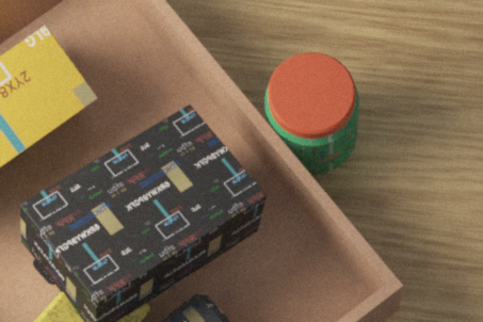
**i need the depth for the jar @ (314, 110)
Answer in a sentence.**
The jar @ (314, 110) has a depth from the camera of 124.5 cm.

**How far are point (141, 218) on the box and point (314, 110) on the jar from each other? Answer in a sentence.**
As the crow flies, point (141, 218) on the box to point (314, 110) on the jar is 16.3 cm.

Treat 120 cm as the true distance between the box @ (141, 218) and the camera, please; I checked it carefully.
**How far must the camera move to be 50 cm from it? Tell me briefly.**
That would be 70 cm.

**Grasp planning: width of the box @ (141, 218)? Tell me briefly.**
For the box @ (141, 218), the width is 11.2 cm.

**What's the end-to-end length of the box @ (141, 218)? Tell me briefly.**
The longest visible dimension of the box @ (141, 218) is 16.8 cm.

